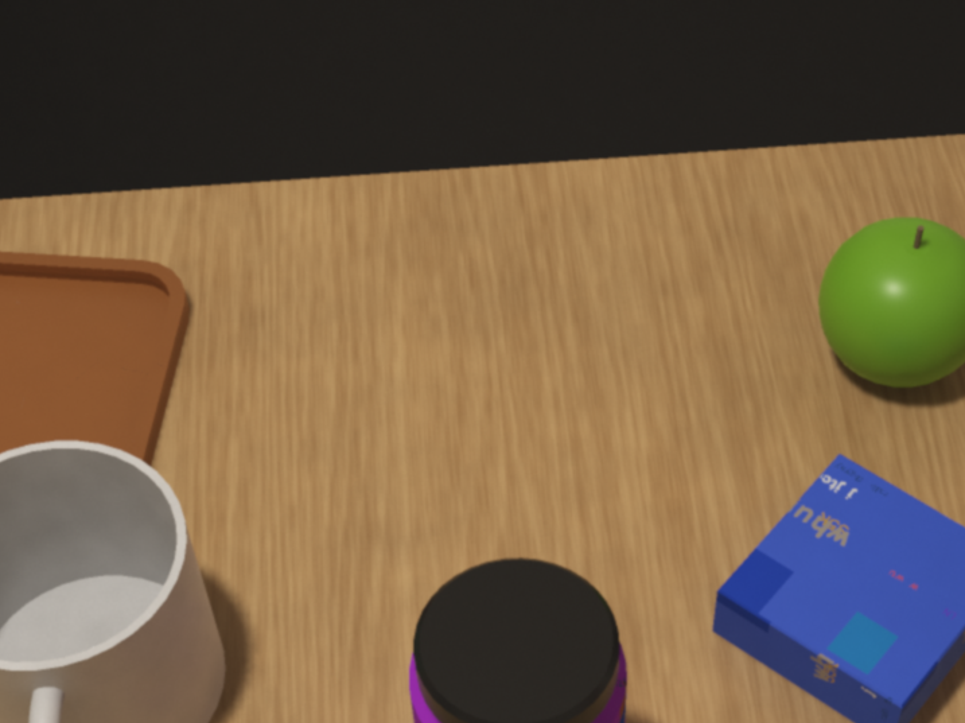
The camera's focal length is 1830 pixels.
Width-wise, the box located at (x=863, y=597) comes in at 8cm.
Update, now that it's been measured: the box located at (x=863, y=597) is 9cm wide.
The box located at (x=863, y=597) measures 9cm across.
